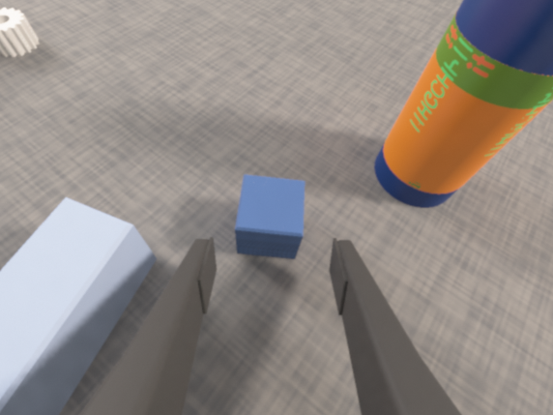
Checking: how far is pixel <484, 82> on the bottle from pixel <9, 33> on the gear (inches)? 10.7
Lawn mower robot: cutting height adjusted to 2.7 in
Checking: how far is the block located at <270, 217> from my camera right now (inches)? 5.2
